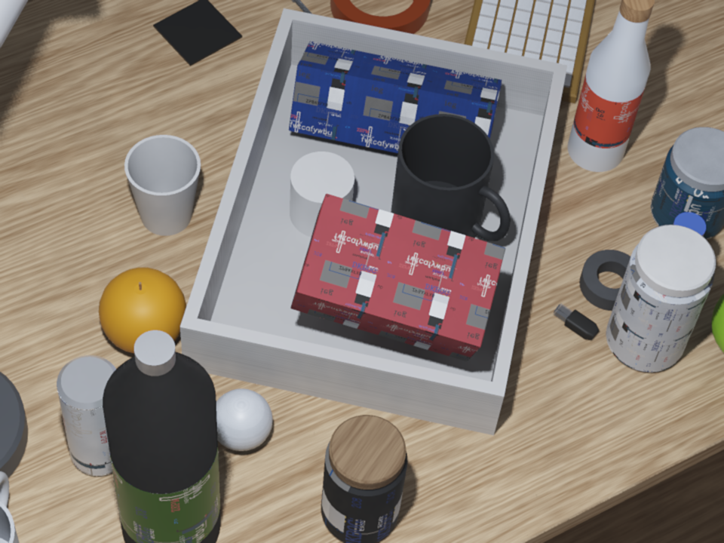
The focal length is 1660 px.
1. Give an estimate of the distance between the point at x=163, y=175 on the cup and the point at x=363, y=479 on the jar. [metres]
approximately 0.43 meters
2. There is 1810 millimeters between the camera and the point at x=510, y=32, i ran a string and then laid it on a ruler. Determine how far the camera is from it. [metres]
1.81 meters
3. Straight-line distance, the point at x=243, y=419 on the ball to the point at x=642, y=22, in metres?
approximately 0.53 meters
